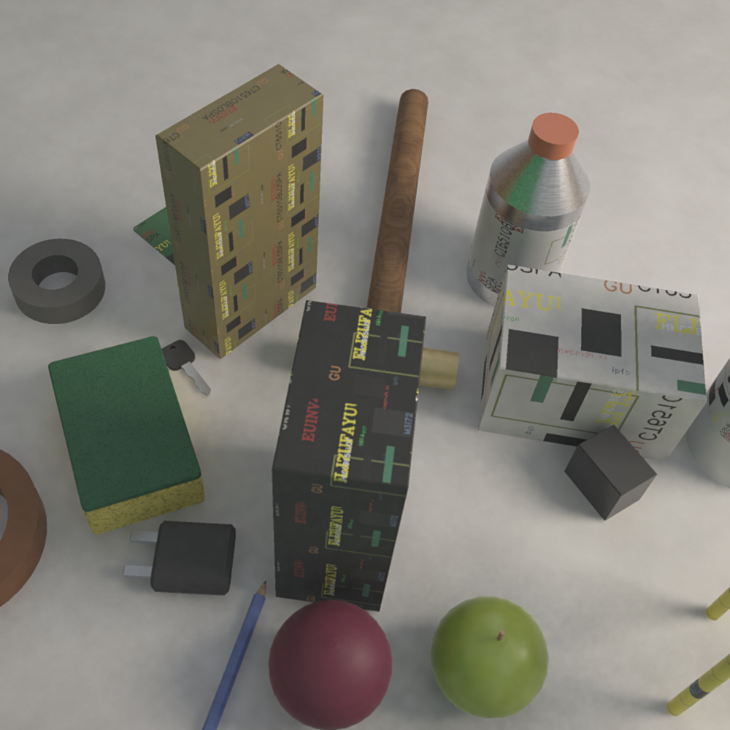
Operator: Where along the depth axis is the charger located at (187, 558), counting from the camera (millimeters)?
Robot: 541
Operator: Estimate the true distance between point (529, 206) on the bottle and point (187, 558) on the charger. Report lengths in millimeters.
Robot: 309
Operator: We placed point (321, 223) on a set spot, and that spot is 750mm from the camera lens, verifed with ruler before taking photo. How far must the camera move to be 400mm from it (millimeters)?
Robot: 350
